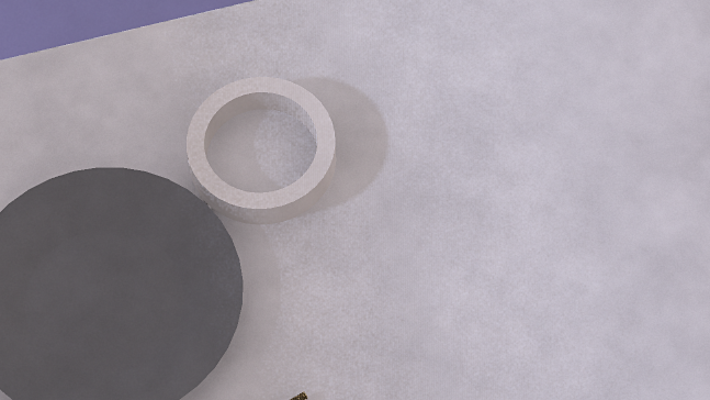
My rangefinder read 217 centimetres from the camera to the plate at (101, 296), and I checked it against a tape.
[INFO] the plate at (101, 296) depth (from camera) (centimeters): 217
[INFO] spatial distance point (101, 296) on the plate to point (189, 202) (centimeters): 11
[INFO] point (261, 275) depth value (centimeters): 218
